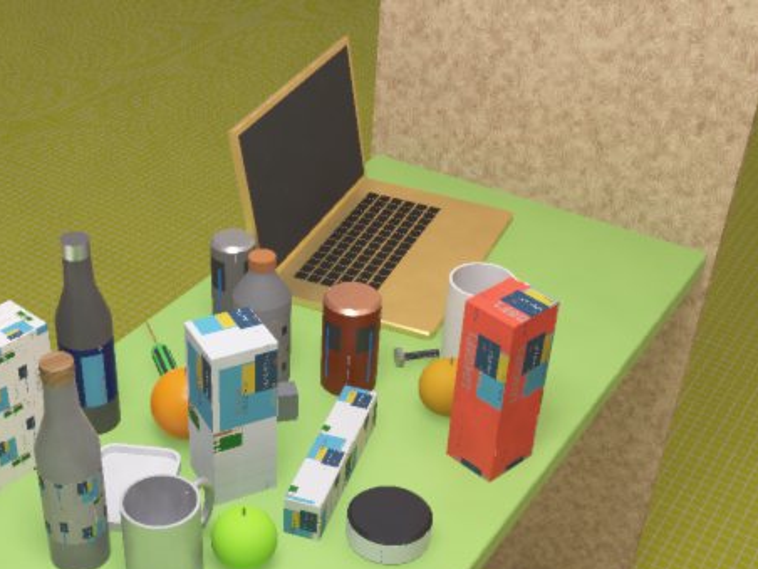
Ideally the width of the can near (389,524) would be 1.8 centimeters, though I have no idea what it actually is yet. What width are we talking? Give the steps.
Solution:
Depth ≈ 115.1 cm
Opposite edges: (346, 525), (431, 525)
Span in the image = 431 − 346 = 85 px
Focal length ≈ 1180 px
Actual span = depth × span in the image ÷ focal length = 115.1 × 85 ÷ 1180 = 8.3 cm
